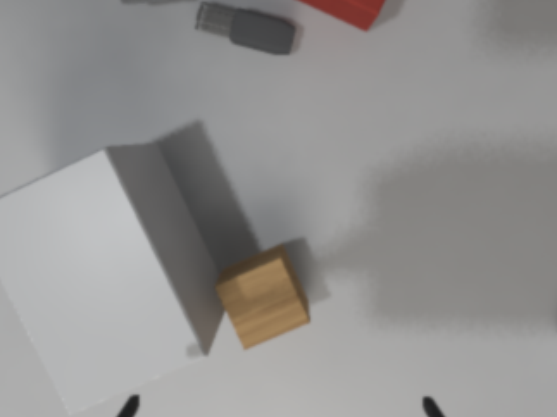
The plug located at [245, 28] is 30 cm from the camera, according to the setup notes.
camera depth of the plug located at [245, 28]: 30 cm
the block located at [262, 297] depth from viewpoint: 30 cm
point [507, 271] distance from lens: 33 cm
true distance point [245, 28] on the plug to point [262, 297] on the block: 15 cm
